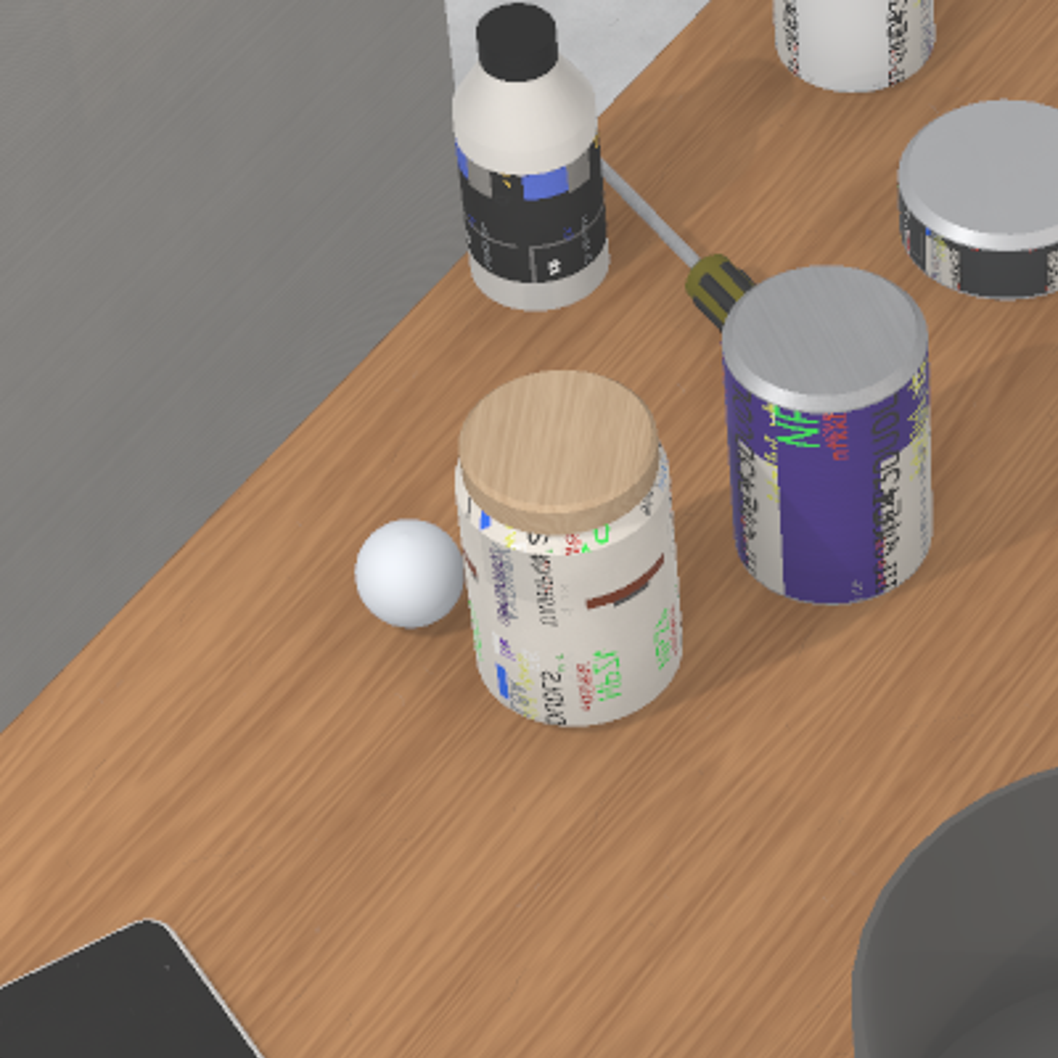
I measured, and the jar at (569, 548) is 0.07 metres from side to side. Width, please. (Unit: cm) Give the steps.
Real size = 7.0 cm (your figure)
No estimate is needed, so the answer is 7.0 cm.
